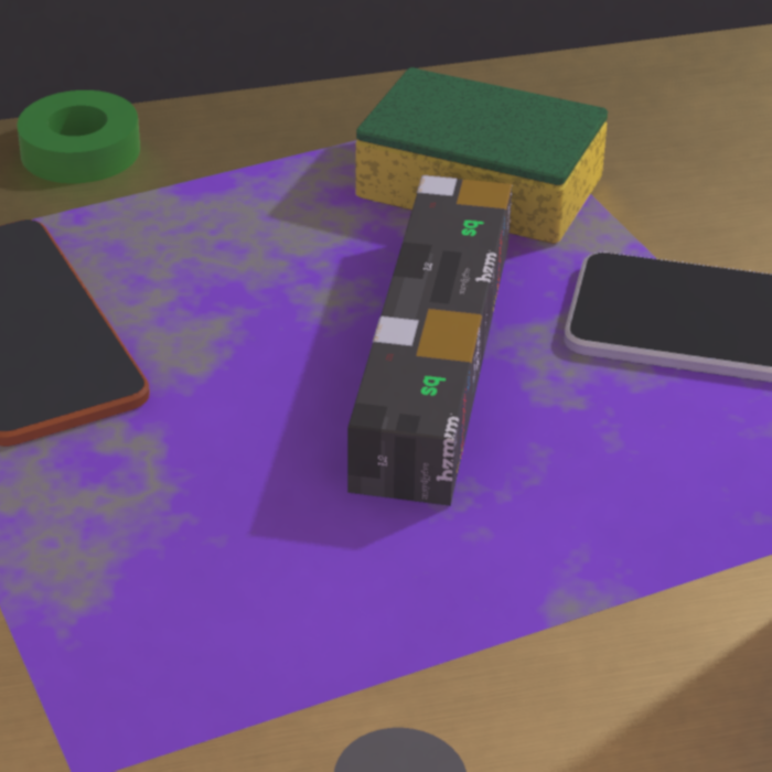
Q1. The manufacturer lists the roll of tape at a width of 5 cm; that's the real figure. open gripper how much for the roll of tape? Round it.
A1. 5 cm

